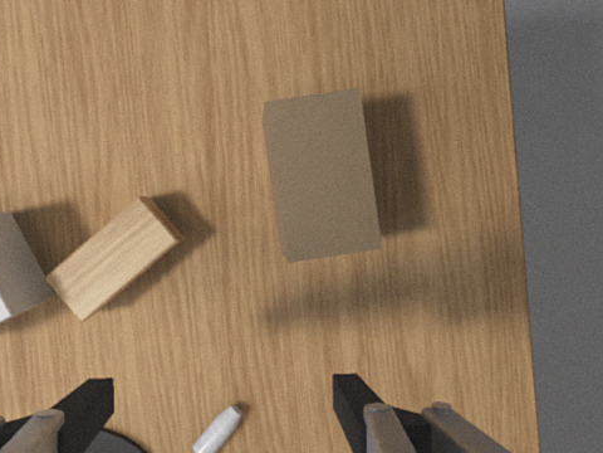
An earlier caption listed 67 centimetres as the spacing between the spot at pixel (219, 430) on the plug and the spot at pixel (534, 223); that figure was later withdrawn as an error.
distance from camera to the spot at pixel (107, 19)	22 centimetres
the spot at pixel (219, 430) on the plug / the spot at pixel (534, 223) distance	87 centimetres
